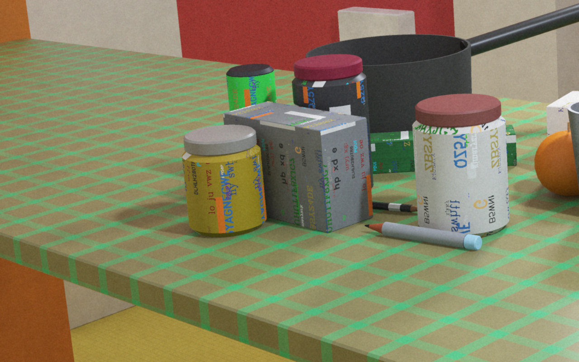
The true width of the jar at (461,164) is 0.09 meters.
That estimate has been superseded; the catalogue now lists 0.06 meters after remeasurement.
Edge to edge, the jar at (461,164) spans 0.06 meters.
